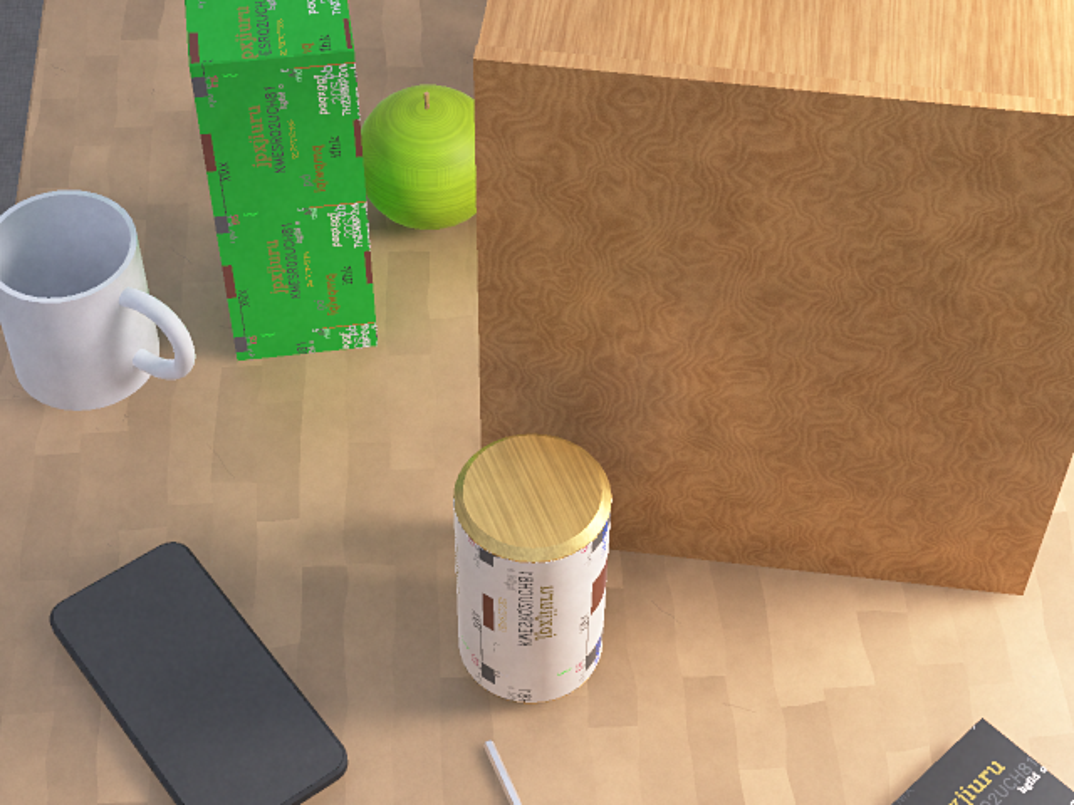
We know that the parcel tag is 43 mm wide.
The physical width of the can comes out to 63 mm.
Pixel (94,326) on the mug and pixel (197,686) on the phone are 187 mm apart.
